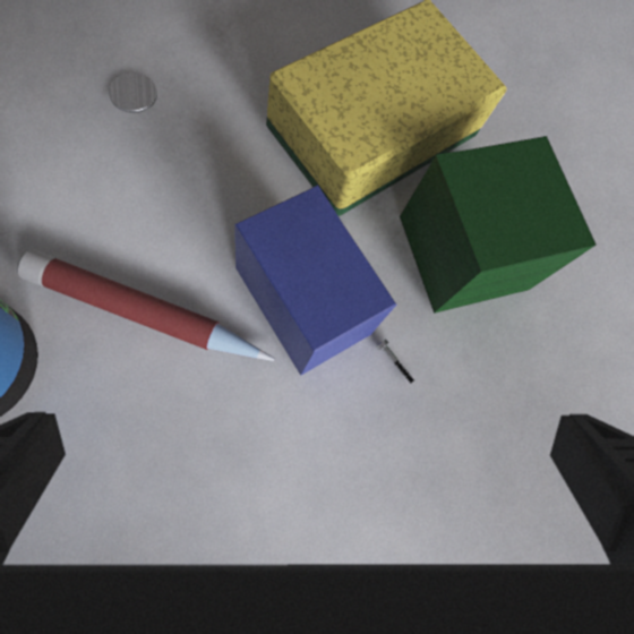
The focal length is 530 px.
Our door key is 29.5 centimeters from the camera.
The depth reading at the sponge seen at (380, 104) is 21.9 centimeters.
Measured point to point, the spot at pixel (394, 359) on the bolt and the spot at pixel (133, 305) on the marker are 10.6 centimeters apart.
